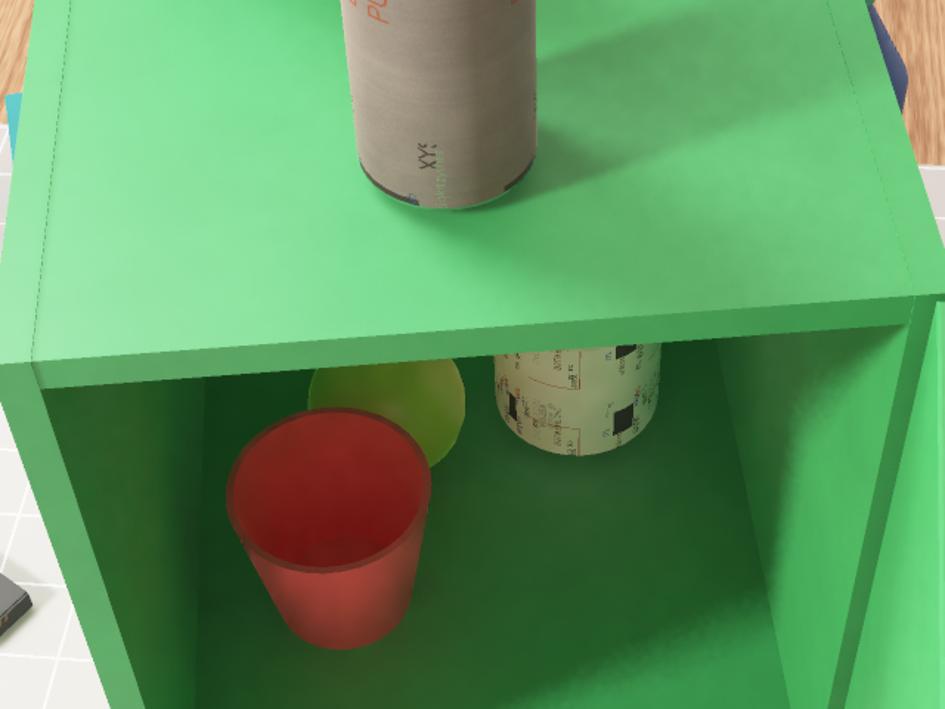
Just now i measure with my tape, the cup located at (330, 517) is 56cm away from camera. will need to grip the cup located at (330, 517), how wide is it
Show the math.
Distance from the camera ≈ 56.0 cm (from the question)
Edge pixels: (227, 506), (419, 543)
Apparent span = √((419 − 227)² + (543 − 506)²) = 196 px
Focal length ≈ 1880 px
Physical span = distance from the camera × apparent span ÷ focal length = 56.0 × 196 ÷ 1880 = 5.8 cm
